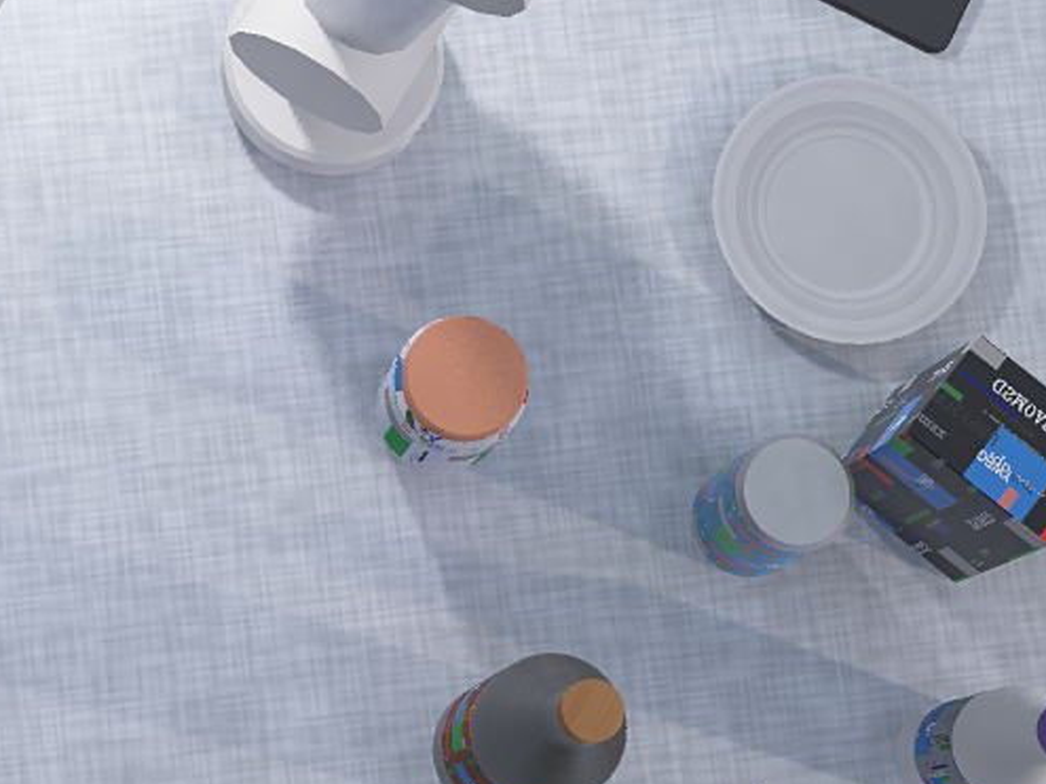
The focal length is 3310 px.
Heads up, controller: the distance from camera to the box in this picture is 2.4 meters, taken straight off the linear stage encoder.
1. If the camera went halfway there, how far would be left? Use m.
1.2
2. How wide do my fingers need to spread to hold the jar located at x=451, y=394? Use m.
0.1
